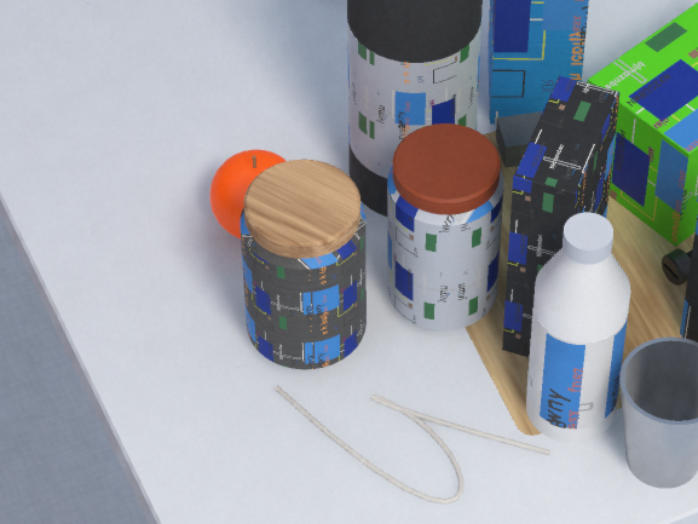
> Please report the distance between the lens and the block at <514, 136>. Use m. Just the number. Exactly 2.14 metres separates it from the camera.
2.14
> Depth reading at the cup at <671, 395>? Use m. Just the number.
1.94
